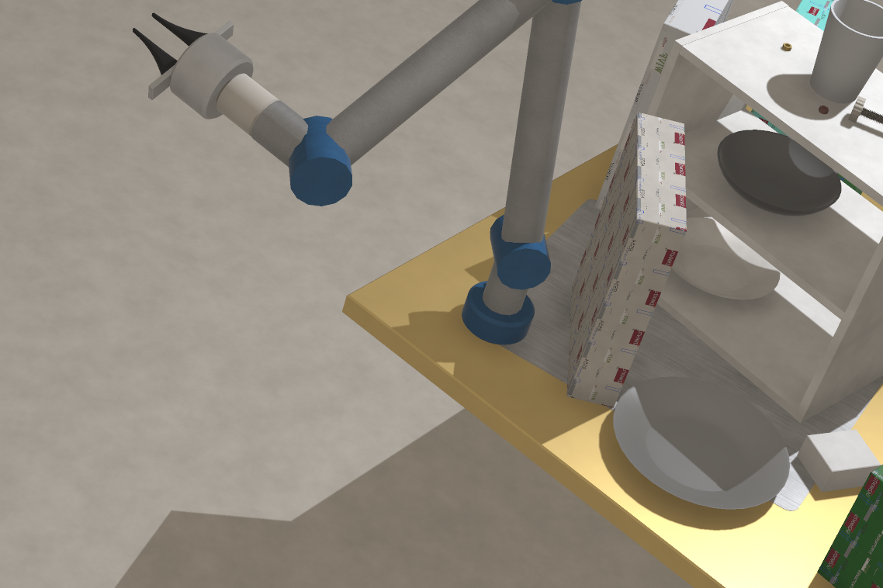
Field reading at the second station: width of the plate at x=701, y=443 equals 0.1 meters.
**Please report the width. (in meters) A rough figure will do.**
0.1 meters wide.

